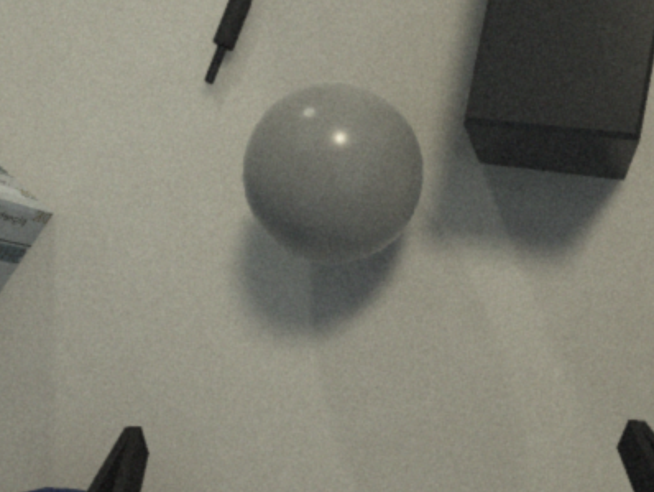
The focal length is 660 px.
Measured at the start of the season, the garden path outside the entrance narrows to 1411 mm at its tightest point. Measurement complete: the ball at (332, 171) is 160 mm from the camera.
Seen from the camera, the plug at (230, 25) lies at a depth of 225 mm.
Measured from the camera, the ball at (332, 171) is 160 mm away.
